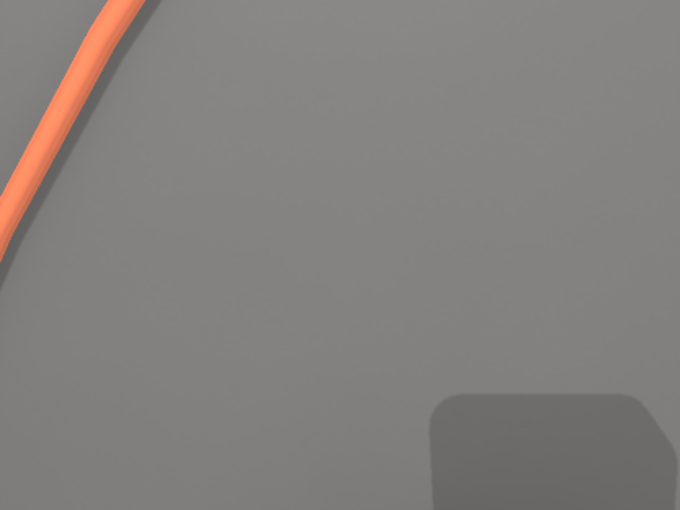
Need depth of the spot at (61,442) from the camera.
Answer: 5 inches
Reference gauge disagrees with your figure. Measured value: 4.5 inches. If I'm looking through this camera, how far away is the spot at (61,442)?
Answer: 4.5 inches
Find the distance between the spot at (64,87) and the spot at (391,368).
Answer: 2.1 inches
